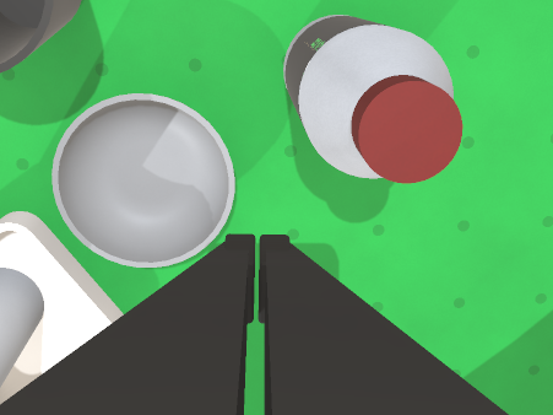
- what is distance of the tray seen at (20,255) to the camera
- The tray seen at (20,255) has a depth from the camera of 349 millimeters.
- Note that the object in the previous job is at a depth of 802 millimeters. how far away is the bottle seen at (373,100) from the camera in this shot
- Relative to the camera, the bottle seen at (373,100) sits at a depth of 182 millimeters.
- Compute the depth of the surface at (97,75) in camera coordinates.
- The distance between the lens and the surface at (97,75) is 323 millimeters.
